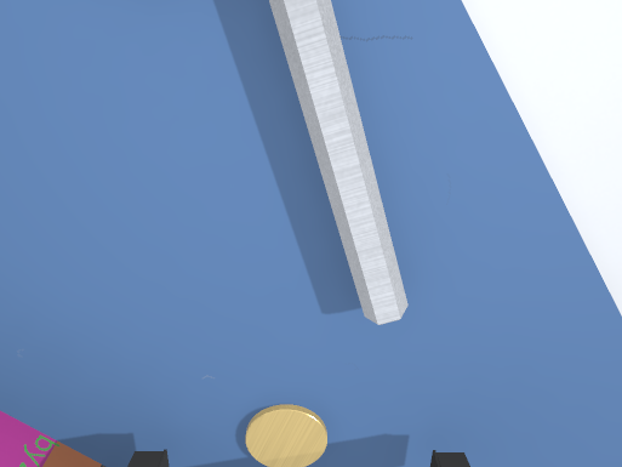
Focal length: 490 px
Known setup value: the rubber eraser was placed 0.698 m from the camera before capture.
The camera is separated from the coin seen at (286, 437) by 0.112 m.
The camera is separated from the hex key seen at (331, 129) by 0.079 m.
